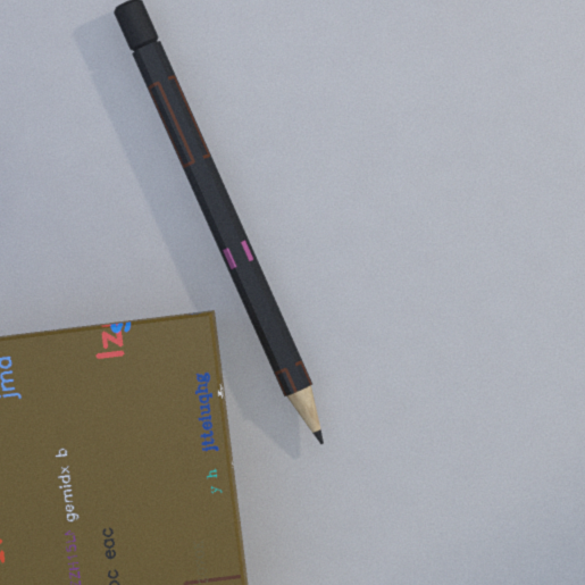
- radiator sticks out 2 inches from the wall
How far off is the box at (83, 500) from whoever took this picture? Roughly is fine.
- approximately 26 inches
